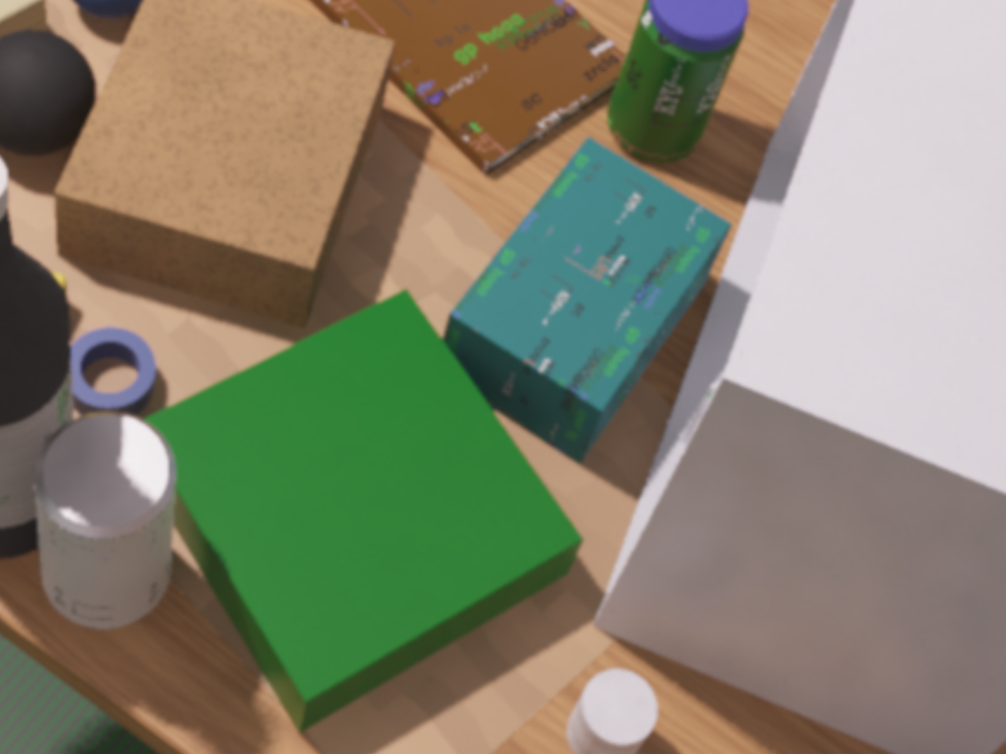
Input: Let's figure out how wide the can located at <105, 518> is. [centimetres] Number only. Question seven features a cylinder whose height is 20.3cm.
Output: 6.2
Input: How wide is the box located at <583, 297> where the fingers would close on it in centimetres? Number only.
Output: 10.4
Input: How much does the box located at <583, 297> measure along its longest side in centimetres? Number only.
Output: 16.4
